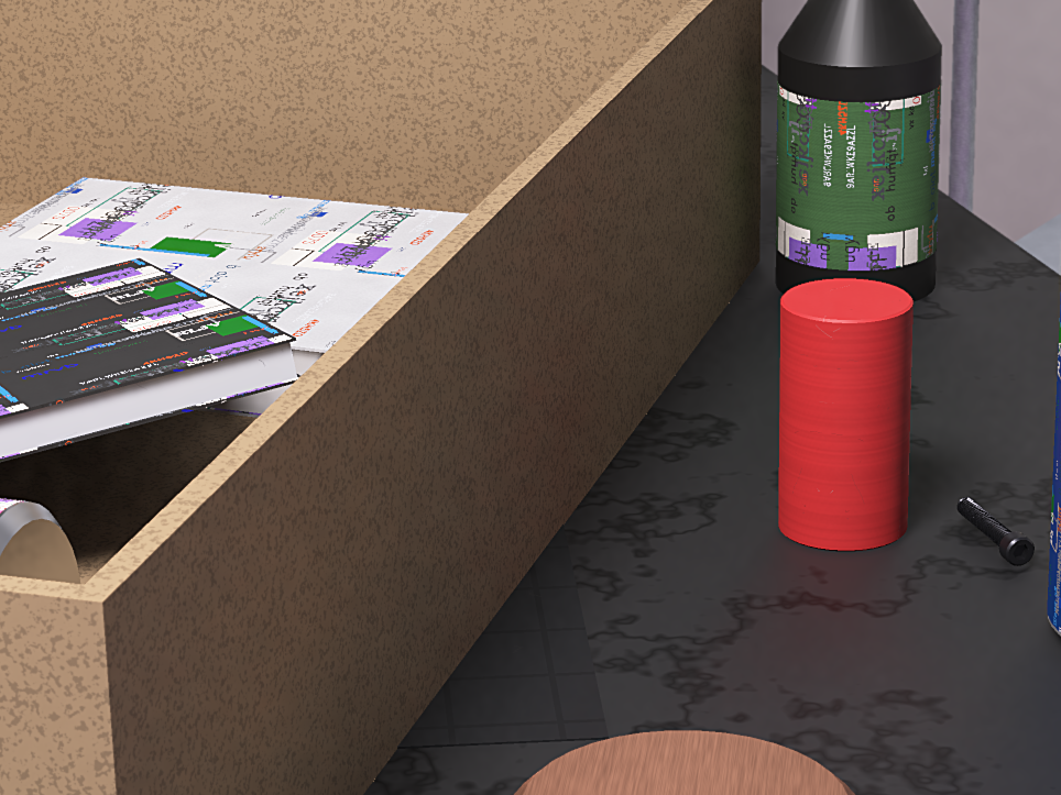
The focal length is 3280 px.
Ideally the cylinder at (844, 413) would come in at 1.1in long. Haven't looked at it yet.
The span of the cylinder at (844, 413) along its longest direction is 3.2in.
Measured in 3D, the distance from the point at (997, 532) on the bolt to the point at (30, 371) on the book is 11.6in.
